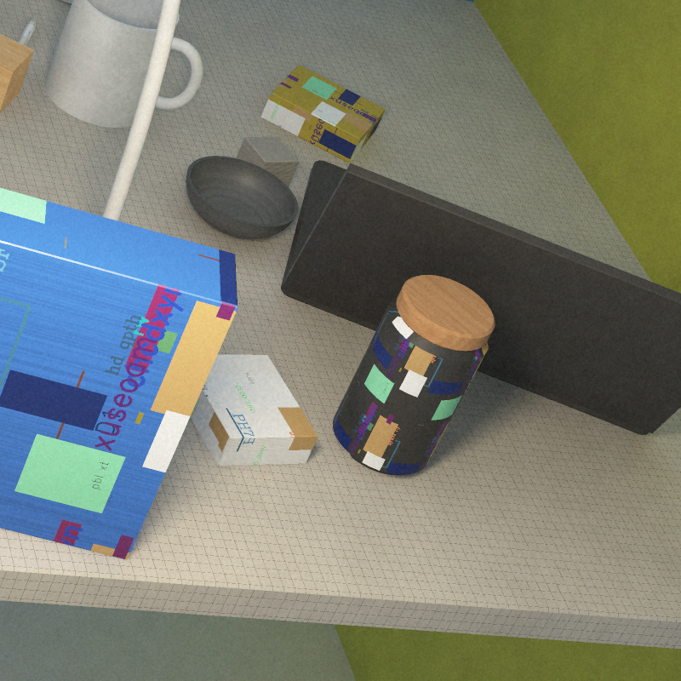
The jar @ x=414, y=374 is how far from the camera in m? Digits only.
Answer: 1.49
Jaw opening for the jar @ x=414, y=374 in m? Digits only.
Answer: 0.07
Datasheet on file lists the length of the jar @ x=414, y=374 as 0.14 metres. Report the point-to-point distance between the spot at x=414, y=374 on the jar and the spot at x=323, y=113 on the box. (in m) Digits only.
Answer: 0.44
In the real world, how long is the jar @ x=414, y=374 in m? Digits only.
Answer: 0.14
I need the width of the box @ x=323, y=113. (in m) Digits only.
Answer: 0.09
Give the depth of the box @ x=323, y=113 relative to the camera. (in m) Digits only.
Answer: 1.82
